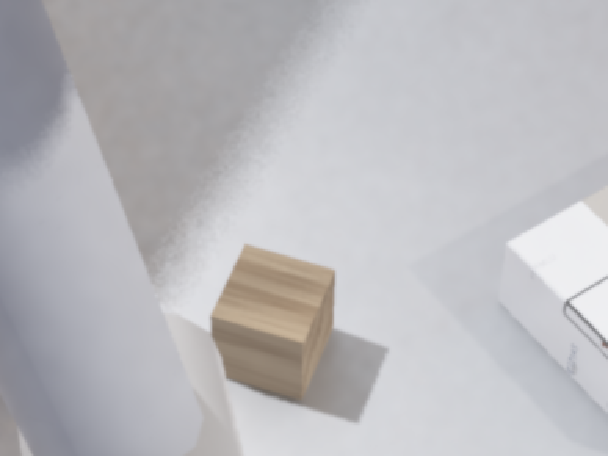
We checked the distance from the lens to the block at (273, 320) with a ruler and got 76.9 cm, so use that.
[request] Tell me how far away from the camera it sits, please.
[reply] Measured from the camera, the block at (273, 320) is 76.9 cm away.
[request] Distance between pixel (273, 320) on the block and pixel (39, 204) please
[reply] The distance from pixel (273, 320) on the block to pixel (39, 204) is 33 cm.
